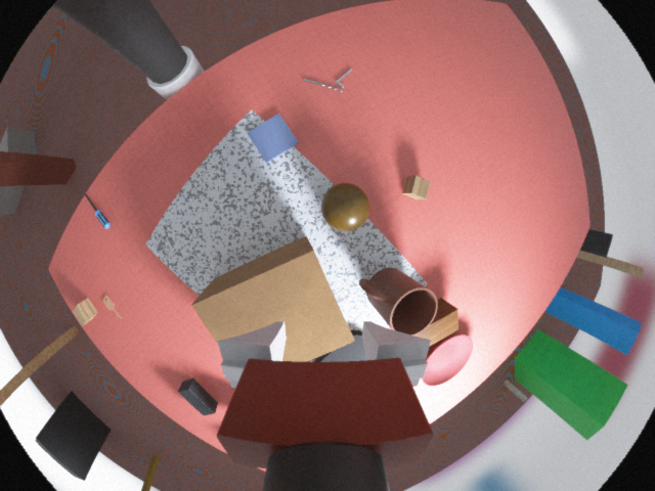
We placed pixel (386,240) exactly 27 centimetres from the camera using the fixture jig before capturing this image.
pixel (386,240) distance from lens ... 27 centimetres
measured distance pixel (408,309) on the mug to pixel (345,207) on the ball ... 15 centimetres
